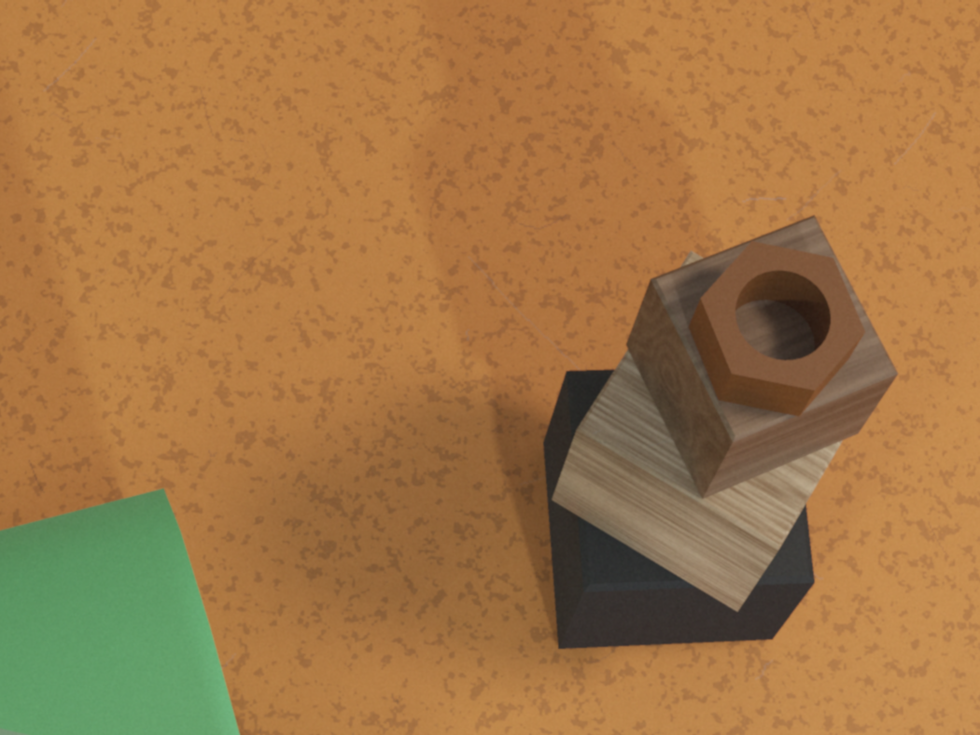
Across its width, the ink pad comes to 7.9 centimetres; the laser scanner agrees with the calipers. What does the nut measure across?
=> about 3.2 centimetres
